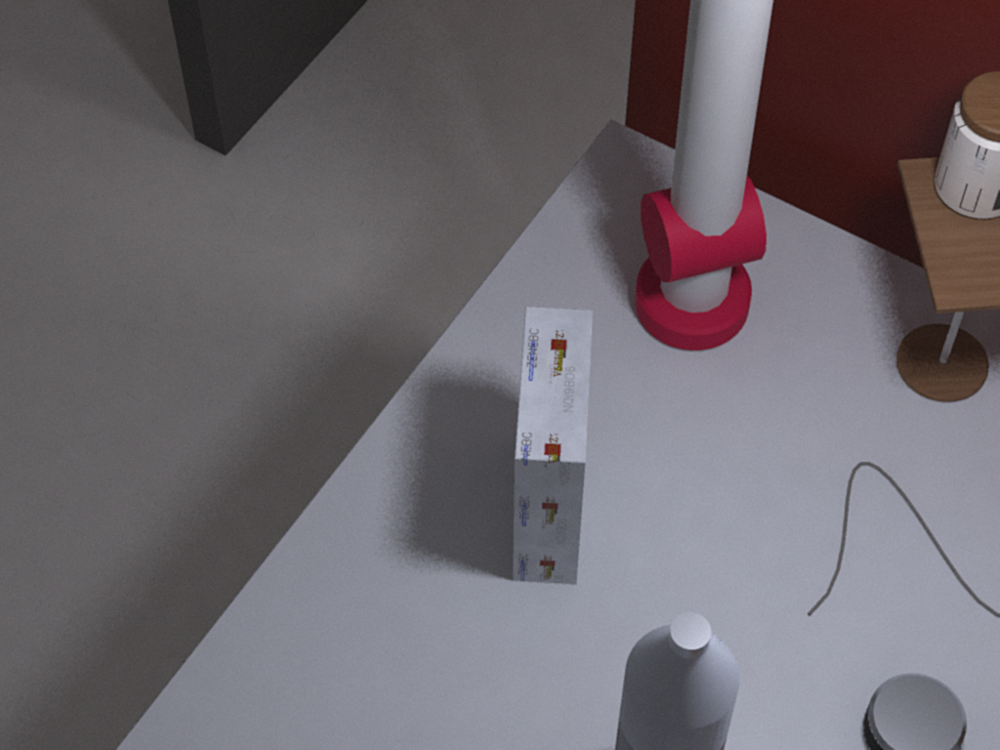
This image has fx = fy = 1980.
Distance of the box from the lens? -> 1.64 meters.
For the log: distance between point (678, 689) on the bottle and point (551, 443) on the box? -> 0.26 meters.
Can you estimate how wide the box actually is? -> 0.06 meters.
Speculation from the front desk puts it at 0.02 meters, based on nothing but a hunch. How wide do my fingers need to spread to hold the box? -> 0.06 meters.
